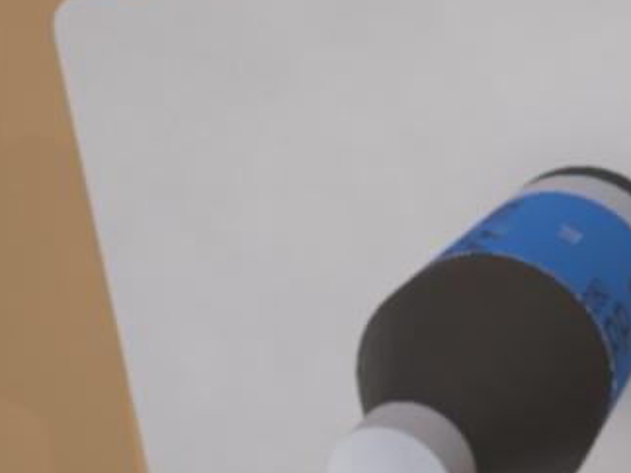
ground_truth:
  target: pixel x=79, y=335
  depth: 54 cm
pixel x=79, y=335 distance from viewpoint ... 54 cm.
